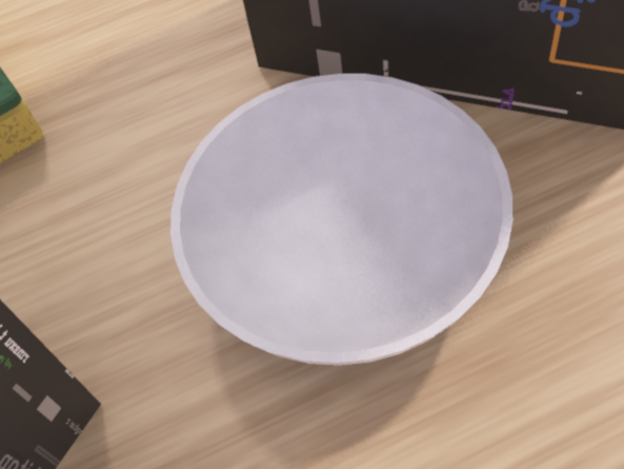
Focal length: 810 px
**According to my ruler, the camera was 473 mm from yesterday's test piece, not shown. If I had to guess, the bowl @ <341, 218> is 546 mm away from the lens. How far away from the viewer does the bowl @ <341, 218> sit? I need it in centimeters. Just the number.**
28.3

